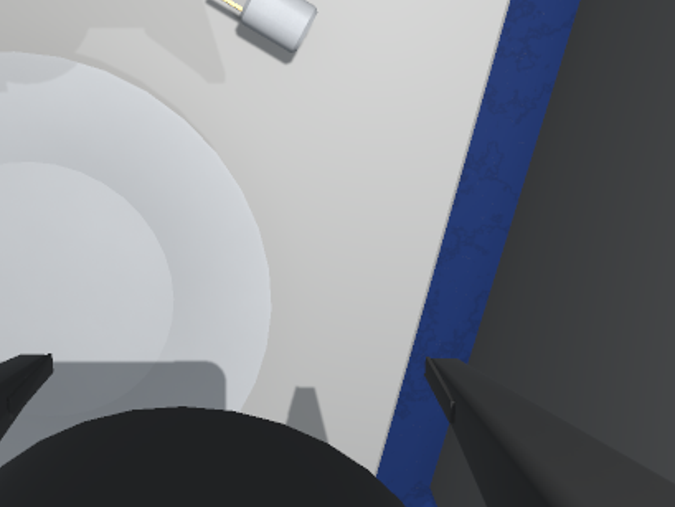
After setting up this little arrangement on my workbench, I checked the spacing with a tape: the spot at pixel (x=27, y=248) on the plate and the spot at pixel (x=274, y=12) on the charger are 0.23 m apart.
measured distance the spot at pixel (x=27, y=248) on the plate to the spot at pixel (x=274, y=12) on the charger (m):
0.23
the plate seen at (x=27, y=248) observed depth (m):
0.44
